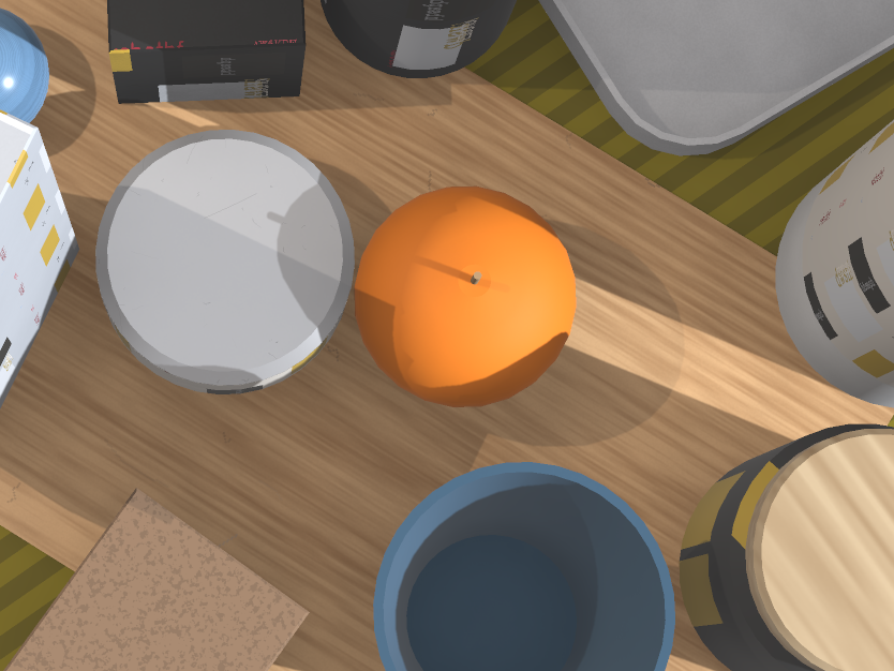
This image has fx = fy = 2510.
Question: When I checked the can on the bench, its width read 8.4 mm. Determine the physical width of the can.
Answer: It looks closer to 8.4 cm, so I'd double-check that 8.4 mm.

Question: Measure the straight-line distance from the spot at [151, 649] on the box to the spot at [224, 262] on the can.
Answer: 14.3 cm

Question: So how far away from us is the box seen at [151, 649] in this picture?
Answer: 74.2 cm

